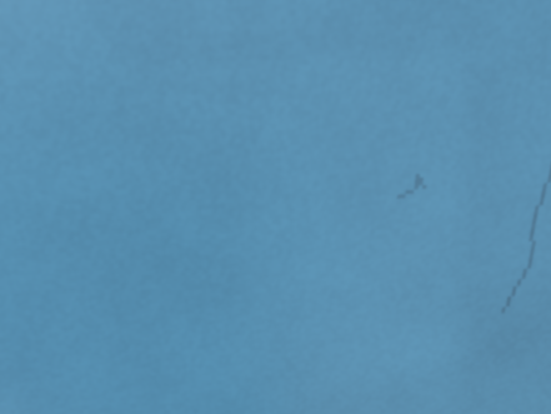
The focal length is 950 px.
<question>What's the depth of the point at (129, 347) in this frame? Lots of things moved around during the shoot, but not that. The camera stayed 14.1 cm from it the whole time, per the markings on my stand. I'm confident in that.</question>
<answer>14.1 cm.</answer>
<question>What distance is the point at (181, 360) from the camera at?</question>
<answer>14.4 cm.</answer>
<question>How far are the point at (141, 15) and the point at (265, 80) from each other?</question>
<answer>1.9 cm.</answer>
